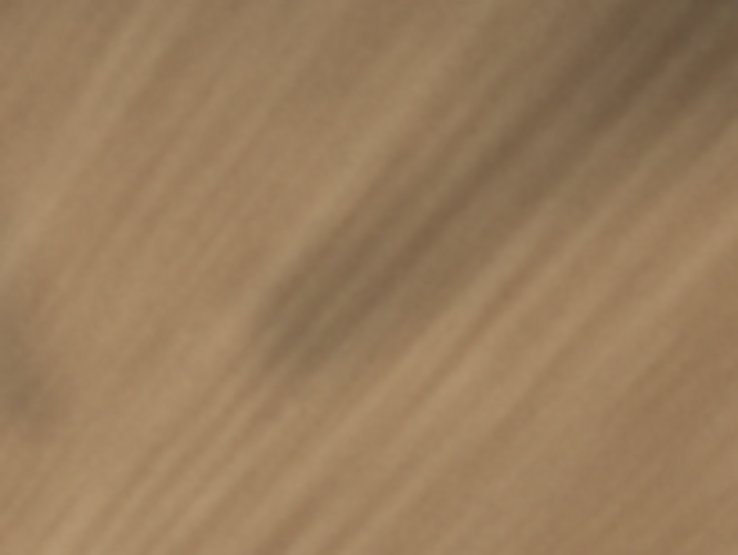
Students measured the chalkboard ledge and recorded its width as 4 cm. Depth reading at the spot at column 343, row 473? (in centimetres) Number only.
17.1
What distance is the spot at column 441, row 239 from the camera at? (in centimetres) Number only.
15.7
